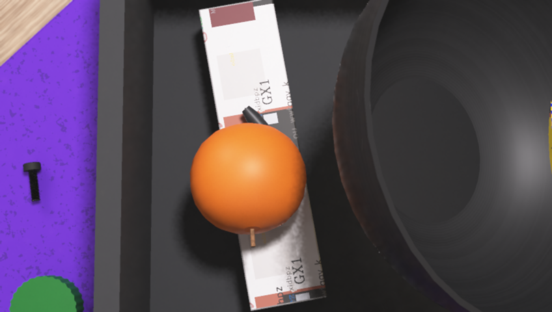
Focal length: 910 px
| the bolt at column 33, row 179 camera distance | 59 cm. |
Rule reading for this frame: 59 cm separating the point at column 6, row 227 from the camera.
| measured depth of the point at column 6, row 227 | 59 cm. |
